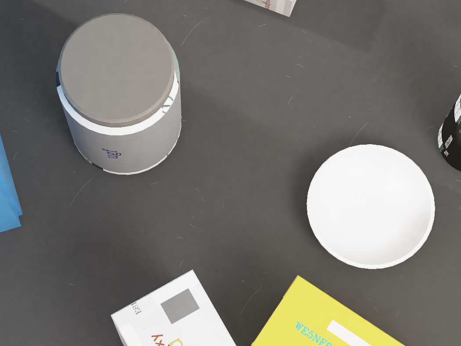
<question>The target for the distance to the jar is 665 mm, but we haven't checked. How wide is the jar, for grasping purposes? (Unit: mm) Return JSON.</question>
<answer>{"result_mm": 85}</answer>
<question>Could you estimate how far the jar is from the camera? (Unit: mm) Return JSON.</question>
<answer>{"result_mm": 903}</answer>
